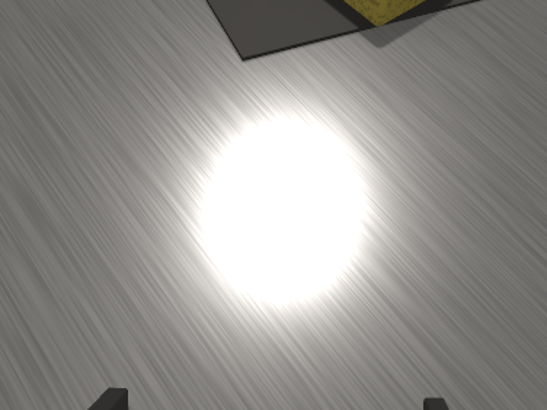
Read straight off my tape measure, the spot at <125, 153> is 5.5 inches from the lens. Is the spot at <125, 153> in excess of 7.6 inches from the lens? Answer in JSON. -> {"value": false}
